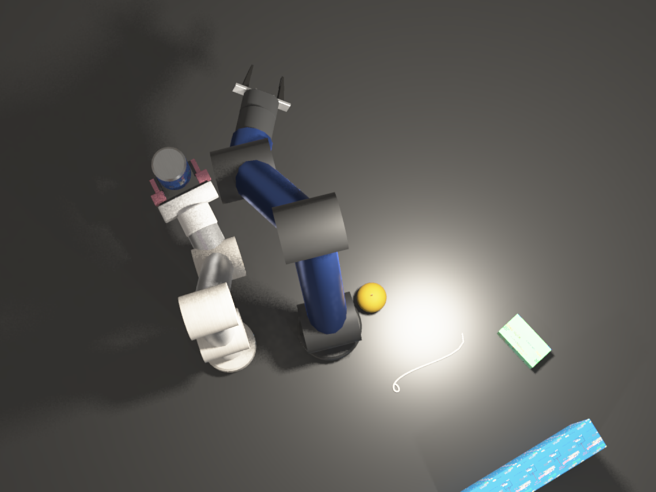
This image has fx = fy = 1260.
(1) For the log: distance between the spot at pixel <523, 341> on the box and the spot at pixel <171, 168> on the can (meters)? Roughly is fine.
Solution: ~0.8 m
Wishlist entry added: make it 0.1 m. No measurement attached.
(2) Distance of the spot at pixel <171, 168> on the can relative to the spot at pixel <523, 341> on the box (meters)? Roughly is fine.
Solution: ~0.8 m
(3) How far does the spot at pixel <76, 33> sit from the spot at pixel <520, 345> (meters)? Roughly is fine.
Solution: ~1.1 m
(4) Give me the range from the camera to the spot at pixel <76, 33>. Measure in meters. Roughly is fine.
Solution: ~2.6 m
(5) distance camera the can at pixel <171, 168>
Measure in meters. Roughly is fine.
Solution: ~2.4 m
